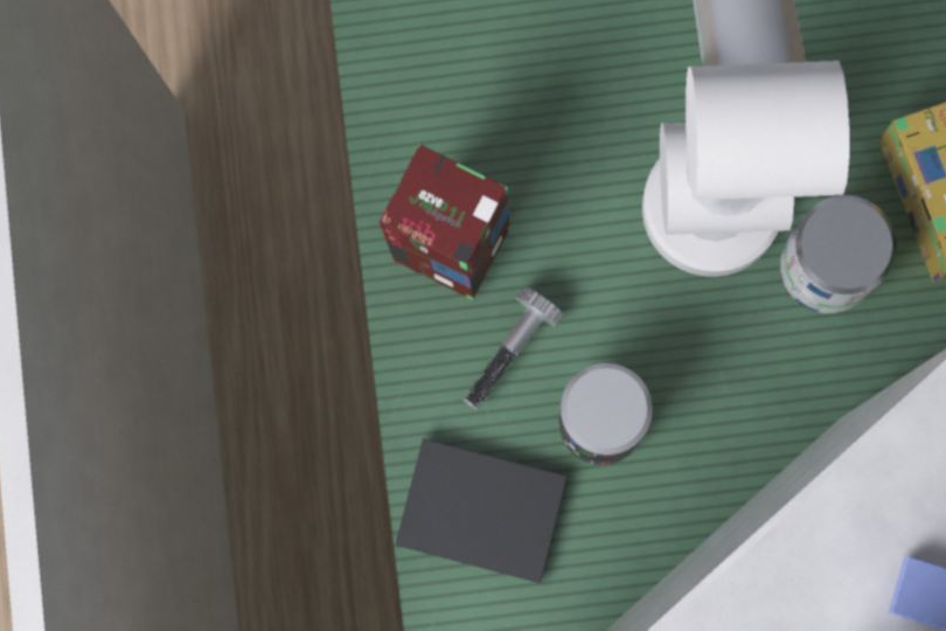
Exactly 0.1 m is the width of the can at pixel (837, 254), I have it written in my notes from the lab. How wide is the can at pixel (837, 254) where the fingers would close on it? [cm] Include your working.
Physical size = 10.0 cm (your figure)
Answer: 10.0 cm
